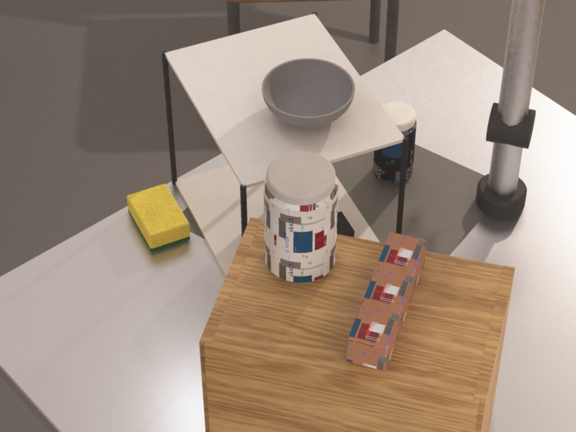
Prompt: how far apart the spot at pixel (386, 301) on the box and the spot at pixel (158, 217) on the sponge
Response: They're about 0.6 m apart.

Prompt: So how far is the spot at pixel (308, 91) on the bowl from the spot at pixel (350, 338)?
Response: Looks like 0.51 m.

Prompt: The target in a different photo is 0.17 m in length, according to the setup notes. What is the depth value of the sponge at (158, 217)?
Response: It's about 2.17 m away.

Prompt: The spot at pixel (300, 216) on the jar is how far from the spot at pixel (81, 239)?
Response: I get 0.63 m.

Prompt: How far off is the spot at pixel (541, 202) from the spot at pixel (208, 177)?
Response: I'd say 0.52 m.

